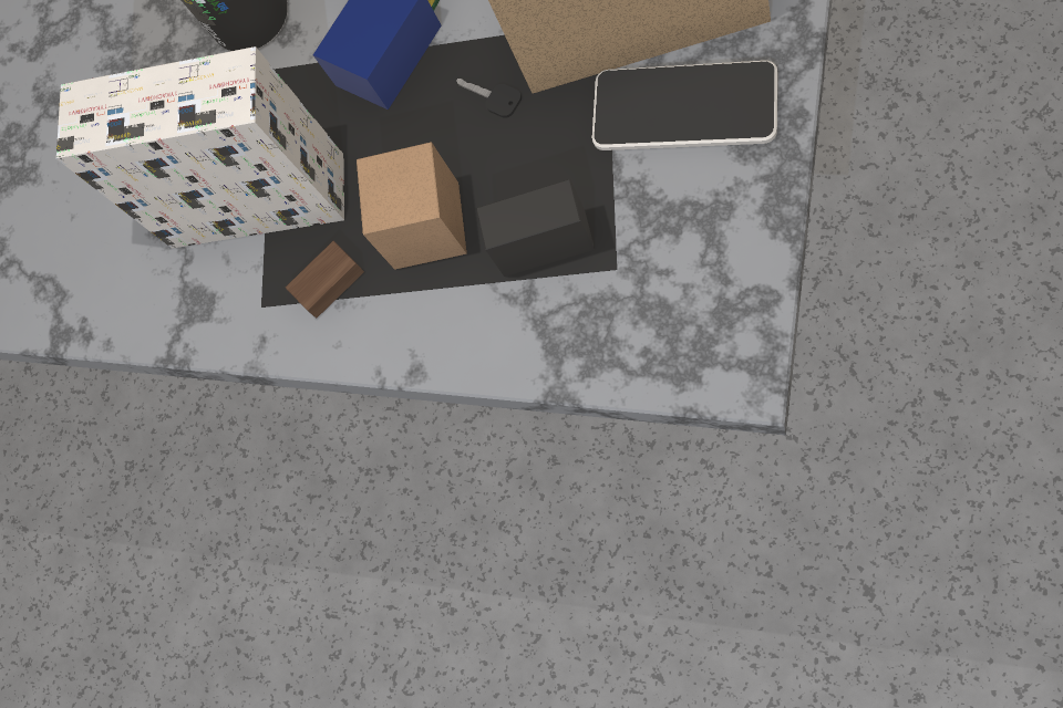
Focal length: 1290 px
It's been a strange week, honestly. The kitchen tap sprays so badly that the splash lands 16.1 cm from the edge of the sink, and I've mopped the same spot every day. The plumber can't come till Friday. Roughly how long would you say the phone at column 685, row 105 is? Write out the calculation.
Distance from the camera ≈ 102.1 cm
Edges: (593, 109), (776, 101)
Span in the image = √((776 - 593)² + (109 - 101)²) = 183 px
Physical span = distance from the camera × span in the image / focal length = 102.1 × 183 / 1290 = 14.5 cm
